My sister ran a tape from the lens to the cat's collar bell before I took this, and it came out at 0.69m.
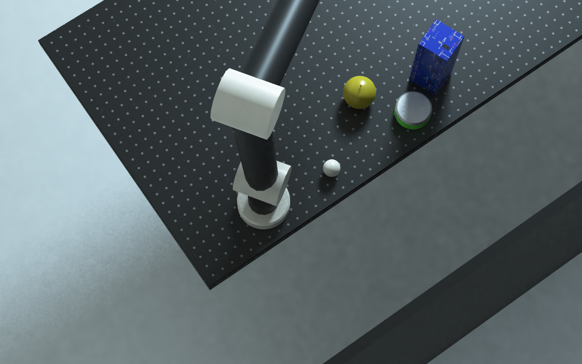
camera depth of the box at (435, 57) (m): 2.49
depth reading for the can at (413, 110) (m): 2.62
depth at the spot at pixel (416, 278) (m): 3.49
